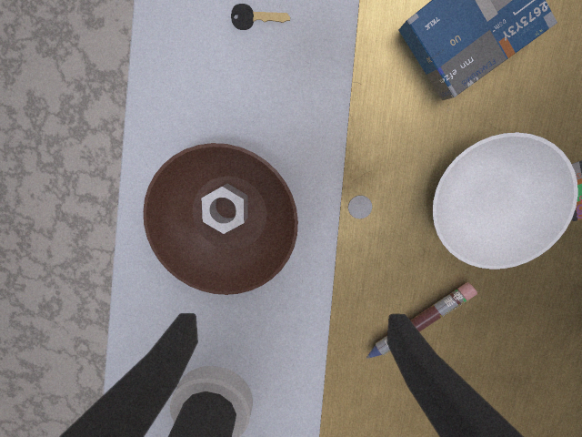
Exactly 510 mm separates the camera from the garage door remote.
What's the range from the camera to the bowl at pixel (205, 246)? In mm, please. 325 mm
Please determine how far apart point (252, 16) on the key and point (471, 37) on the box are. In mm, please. 176 mm
